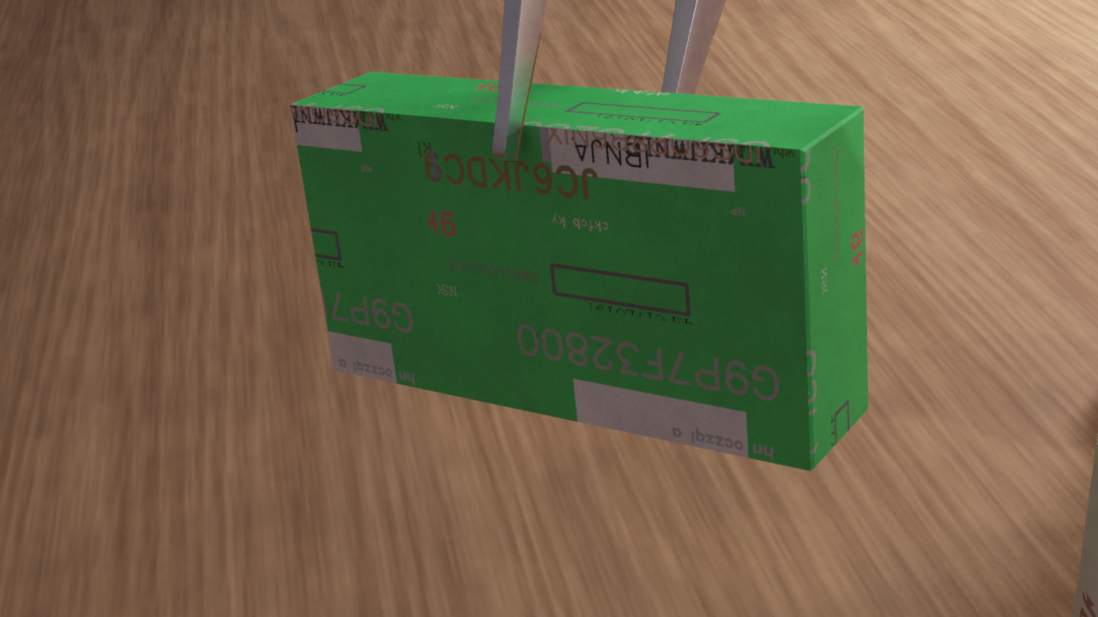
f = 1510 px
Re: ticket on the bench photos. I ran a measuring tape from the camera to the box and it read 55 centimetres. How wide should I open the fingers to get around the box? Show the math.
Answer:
Distance from the camera ~ 55.0 cm (as stated)
Edge pixels: (567, 419), (590, 87)
Apparent span = sqrt((590 - 567)**2 + (419 - 87)**2) = 333 px
Physical span = distance from the camera * apparent span / focal length = 55.0 * 333 / 1510 = 12.1 cm
